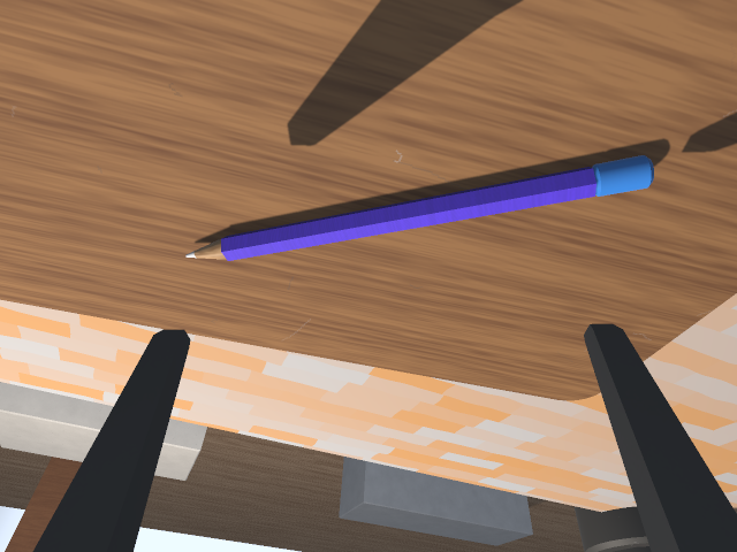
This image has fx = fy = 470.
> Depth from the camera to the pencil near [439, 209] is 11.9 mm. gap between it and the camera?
It looks closer to 11.9 cm, so I'd double-check that 11.9 mm.
